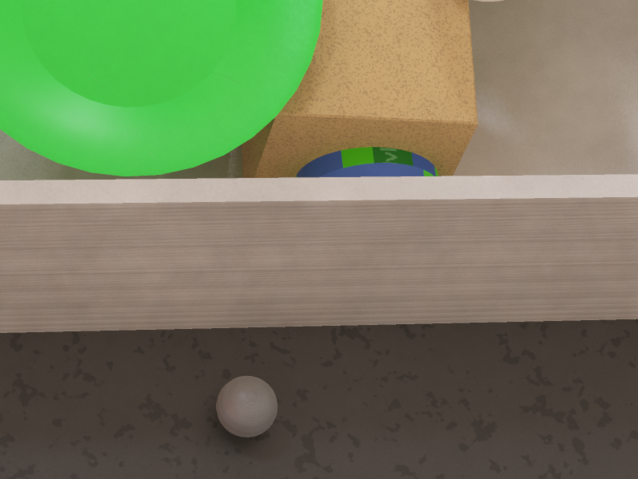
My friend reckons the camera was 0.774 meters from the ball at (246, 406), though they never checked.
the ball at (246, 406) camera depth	1.069 meters
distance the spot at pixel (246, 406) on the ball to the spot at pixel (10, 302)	0.104 meters
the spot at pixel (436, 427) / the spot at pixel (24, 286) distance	0.186 meters
